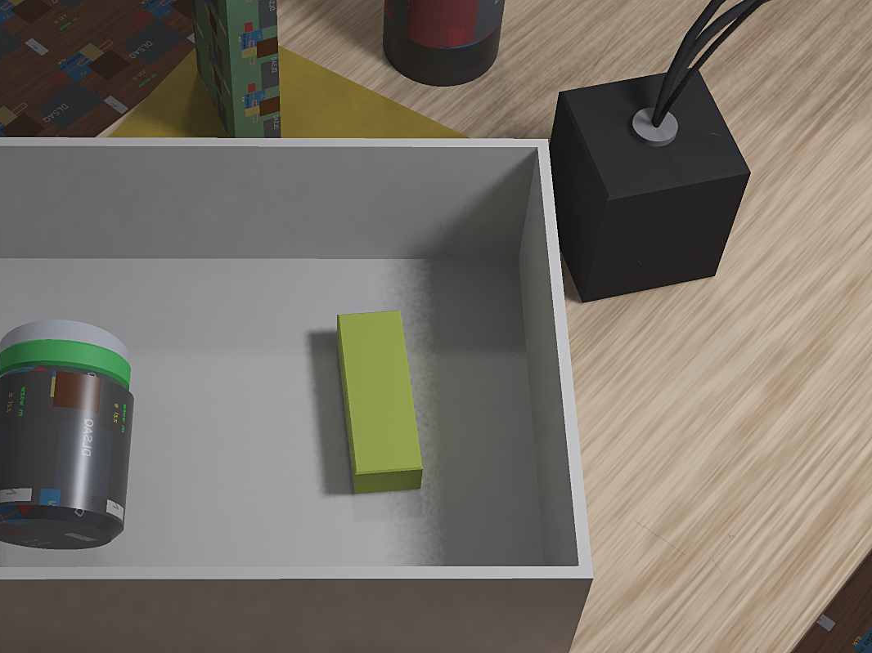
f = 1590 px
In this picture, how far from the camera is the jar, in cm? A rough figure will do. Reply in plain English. Around 83 cm.
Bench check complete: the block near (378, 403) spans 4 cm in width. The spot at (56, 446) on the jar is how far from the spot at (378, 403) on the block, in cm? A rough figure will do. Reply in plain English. It comes to 22 cm.
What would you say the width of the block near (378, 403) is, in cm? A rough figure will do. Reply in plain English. That's given as 4 cm.
